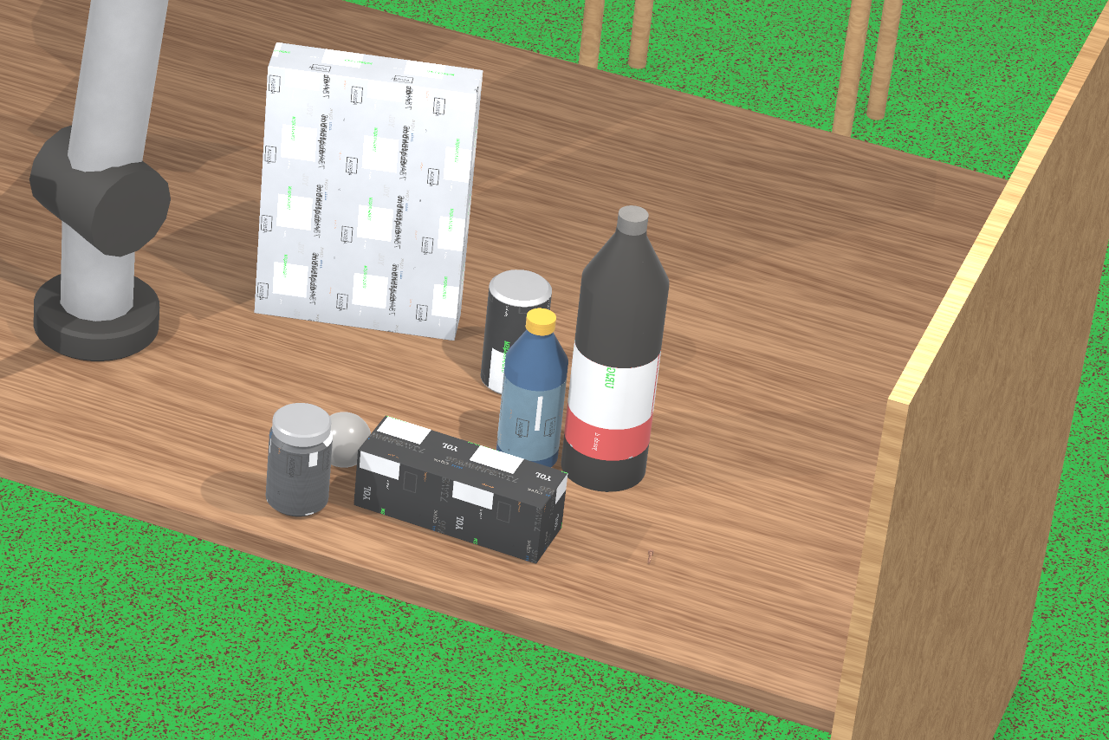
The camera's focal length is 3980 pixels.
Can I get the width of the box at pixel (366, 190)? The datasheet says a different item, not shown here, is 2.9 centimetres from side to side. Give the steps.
Distance ≈ 417.3 cm
Edges: (262, 182), (470, 201)
Size in pixels = √((470 − 262)² + (201 − 182)²) = 209 px
Real size = distance × size in pixels / focal length = 417.3 × 209 / 3980 = 21.9 cm
